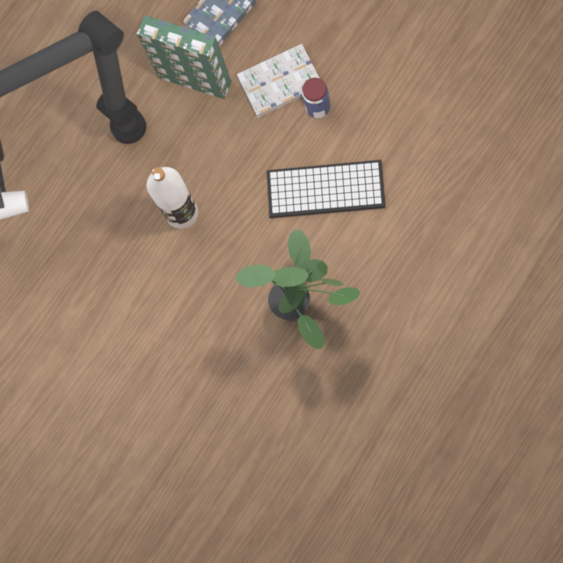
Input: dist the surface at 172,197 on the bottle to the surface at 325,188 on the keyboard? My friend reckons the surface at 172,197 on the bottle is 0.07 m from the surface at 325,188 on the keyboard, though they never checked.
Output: 0.43 m
